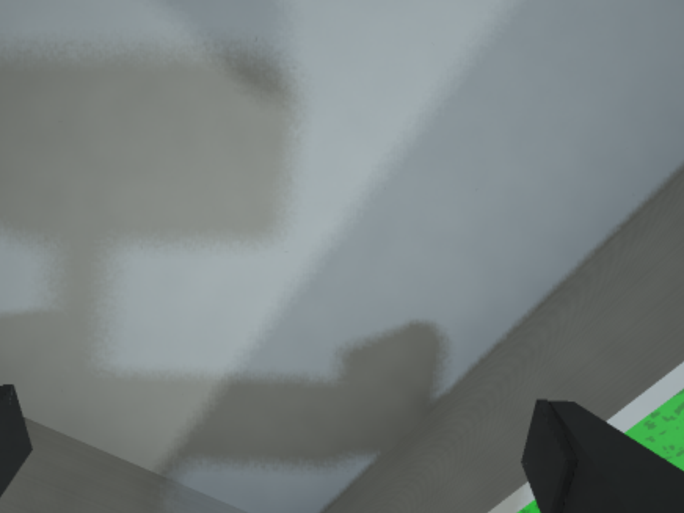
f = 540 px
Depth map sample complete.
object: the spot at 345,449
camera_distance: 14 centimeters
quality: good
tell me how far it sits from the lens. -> 14 centimeters.
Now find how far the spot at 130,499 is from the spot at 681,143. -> 14.7 centimeters.
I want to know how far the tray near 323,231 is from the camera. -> 10.9 centimeters.
